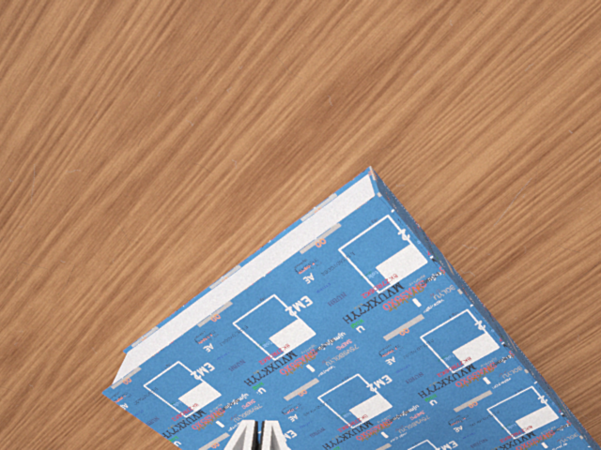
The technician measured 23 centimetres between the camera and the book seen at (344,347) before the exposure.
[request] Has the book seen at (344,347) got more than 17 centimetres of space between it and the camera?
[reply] yes
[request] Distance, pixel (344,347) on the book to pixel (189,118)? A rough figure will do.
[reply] 13 centimetres
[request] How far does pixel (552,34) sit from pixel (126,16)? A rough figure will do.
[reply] 17 centimetres
